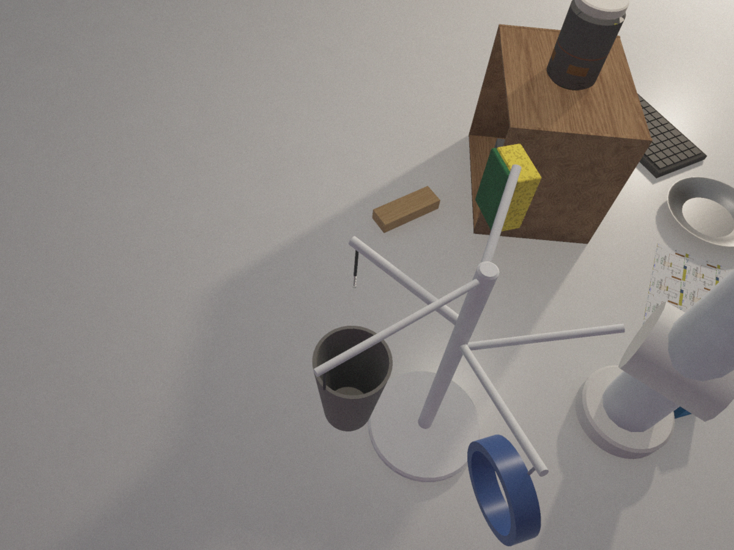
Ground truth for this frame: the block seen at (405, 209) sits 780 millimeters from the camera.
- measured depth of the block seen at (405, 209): 780 millimeters
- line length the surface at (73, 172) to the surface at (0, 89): 226 millimeters
